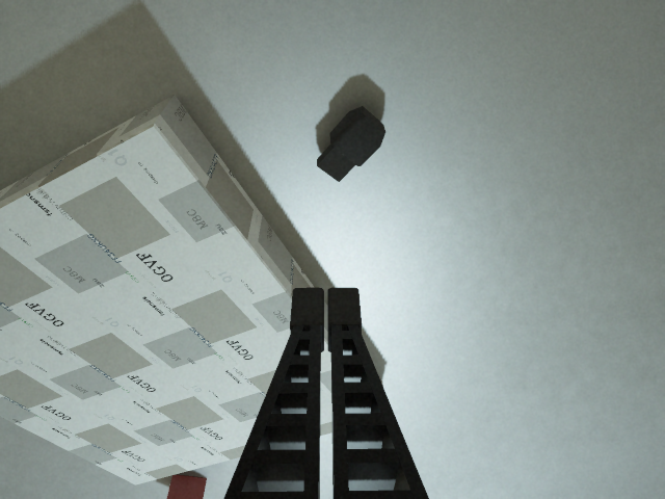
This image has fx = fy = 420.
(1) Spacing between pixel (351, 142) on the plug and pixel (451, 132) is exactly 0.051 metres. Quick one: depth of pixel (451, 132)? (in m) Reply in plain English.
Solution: Pixel (451, 132) is at a depth of 0.204 metres.
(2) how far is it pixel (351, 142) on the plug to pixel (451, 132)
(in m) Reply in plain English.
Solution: The Euclidean distance from pixel (351, 142) on the plug to pixel (451, 132) measures 0.051 metres.
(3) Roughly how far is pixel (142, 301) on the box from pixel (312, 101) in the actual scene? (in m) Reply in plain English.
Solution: The segment joining pixel (142, 301) on the box and pixel (312, 101) has a length of 0.136 metres.
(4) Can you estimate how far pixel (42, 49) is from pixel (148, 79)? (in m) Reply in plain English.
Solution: From pixel (148, 79) to pixel (42, 49) it is 0.042 metres.
